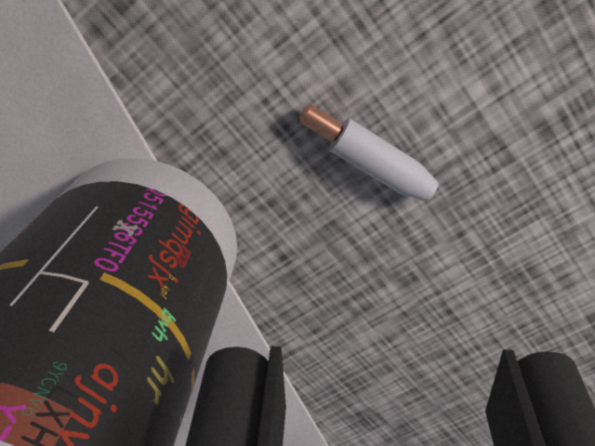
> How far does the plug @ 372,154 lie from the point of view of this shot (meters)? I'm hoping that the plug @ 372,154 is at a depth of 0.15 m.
The camera is 0.135 m from the plug @ 372,154.
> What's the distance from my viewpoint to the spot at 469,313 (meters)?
The spot at 469,313 sits about 0.169 m away.
